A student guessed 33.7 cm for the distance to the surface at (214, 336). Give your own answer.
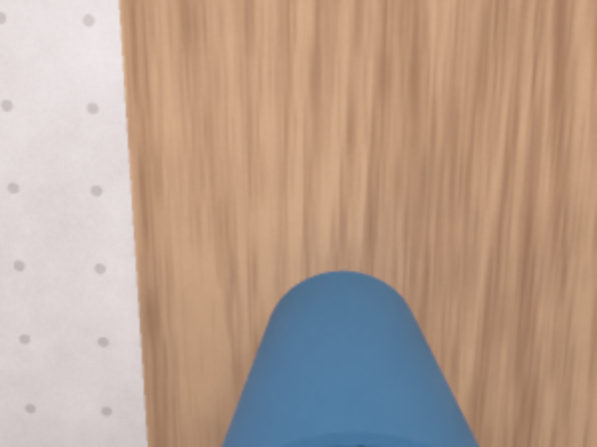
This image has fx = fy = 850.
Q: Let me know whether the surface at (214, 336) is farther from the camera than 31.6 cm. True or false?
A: false
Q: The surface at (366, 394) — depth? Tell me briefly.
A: 17 cm or so.
